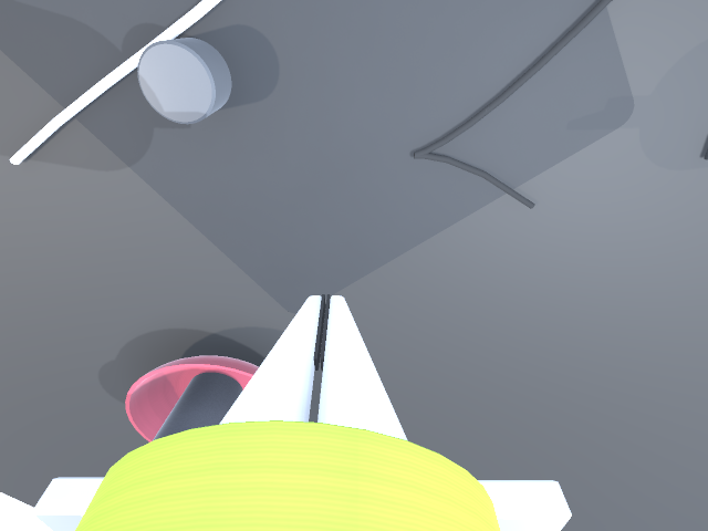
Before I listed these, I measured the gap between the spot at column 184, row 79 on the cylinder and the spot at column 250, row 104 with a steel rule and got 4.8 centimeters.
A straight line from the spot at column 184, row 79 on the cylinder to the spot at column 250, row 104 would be 4.8 centimeters long.
